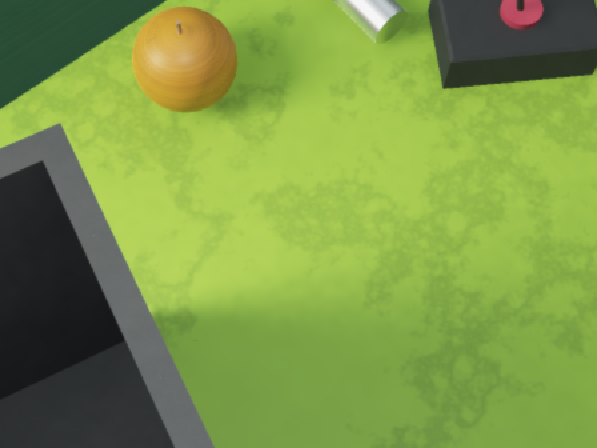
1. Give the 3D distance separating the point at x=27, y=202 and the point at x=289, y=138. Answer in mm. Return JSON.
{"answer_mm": 255}
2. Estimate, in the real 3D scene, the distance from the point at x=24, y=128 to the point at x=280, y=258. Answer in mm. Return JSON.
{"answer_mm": 177}
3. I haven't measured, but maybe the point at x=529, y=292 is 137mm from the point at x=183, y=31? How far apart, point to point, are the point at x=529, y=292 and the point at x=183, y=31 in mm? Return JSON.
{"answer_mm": 246}
